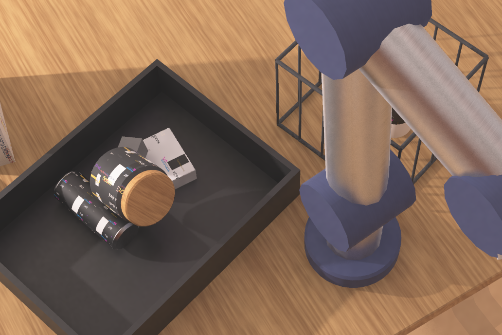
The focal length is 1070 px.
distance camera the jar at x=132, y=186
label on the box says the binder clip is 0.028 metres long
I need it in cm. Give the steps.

True size ≈ 12.3 cm
Edges: (98, 160), (167, 213)
Size in pixels = √((167 - 98)² + (213 - 160)²) = 87 px
Distance = focal length × true size / size in pixels = 1070 × 12.3 / 87 = 151.3 cm
